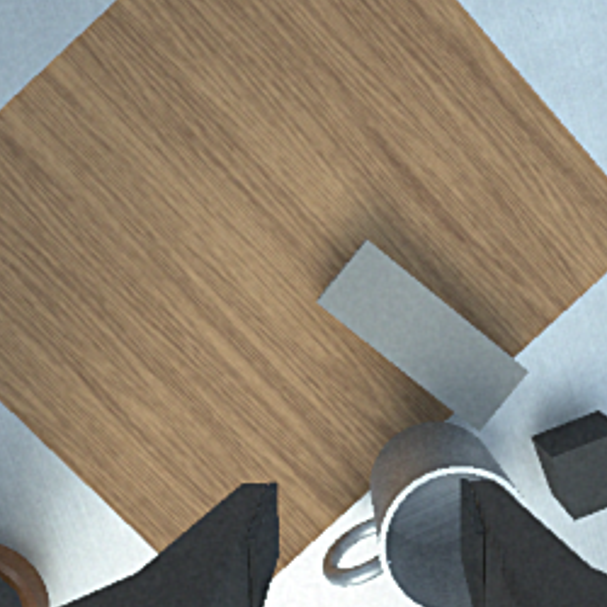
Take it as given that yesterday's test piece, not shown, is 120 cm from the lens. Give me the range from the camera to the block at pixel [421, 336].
The block at pixel [421, 336] has a depth from the camera of 43.1 cm.

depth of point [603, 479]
Point [603, 479] is at a depth of 42.1 cm.

